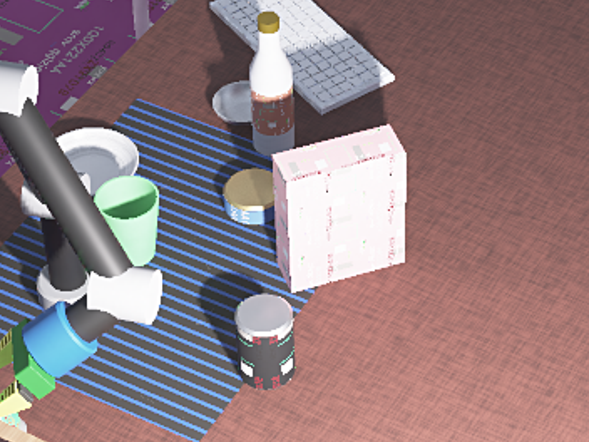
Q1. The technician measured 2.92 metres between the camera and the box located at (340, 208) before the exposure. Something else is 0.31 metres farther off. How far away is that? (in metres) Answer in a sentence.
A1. That comes to 3.23 metres.

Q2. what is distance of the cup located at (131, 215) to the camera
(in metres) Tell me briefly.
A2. Depth: 3.06 metres.

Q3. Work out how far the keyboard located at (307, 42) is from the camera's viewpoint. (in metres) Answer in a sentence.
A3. That's 3.35 metres.

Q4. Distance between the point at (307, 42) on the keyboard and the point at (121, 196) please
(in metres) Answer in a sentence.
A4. I get 0.46 metres.

